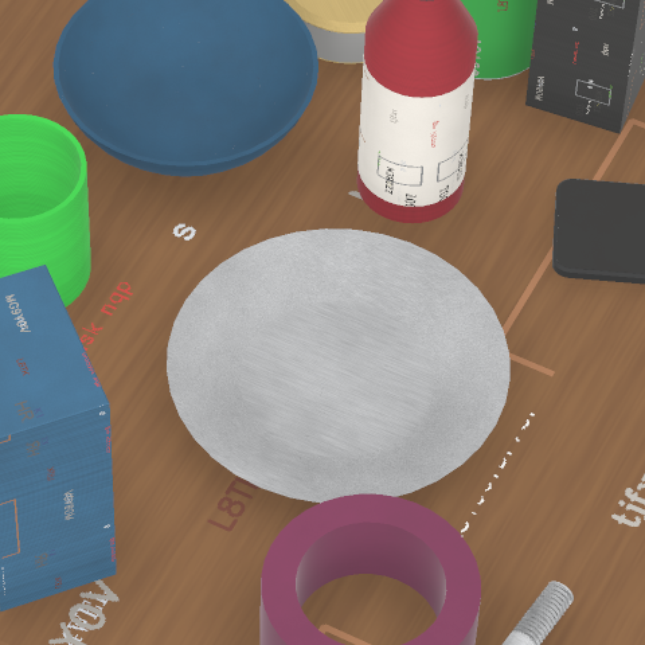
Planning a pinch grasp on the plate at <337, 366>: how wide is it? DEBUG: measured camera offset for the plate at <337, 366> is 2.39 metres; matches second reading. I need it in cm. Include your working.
Distance from the camera = 239.0 cm, as given
Endpoints: (168, 376), (507, 352)
Size in the image = √((507 − 168)² + (376 − 352)²) = 340 px
Focal length ≈ 3280 px
Real size = distance from the camera × size in the image / focal length = 239.0 × 340 / 3280 = 24.8 cm
